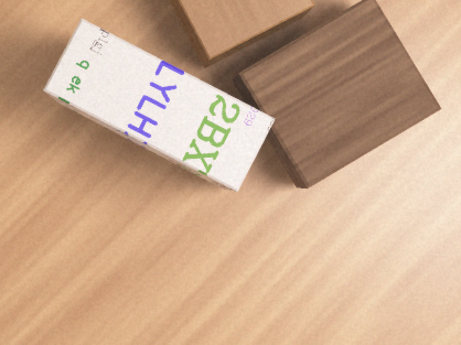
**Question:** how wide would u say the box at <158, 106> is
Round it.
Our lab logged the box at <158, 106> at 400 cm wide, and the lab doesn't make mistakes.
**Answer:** About 3 cm, going by the photo. Is 400 cm a typo?

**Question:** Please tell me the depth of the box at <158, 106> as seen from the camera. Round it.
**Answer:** approximately 47 cm

